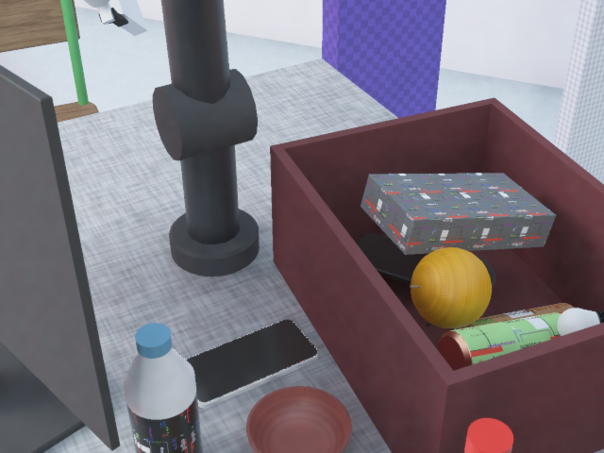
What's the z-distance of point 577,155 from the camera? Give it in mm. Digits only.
2570
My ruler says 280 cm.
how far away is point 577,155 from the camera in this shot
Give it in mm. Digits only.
2800
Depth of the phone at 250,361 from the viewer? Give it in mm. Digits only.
1022
